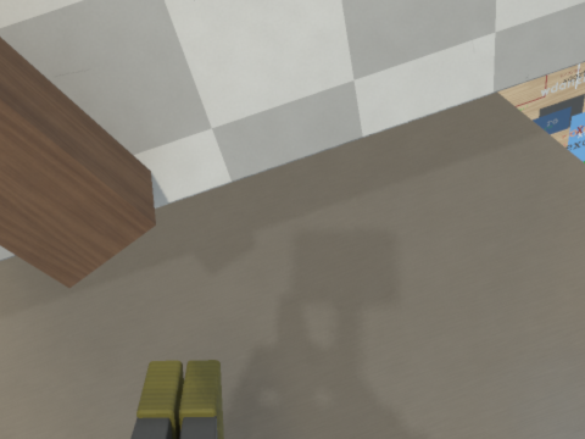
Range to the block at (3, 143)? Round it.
Approx. 15cm.
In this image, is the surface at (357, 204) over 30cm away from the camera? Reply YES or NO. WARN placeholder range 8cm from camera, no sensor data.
YES.
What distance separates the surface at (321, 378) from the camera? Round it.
Approx. 47cm.
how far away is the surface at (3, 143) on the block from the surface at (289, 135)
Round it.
Approx. 10cm.
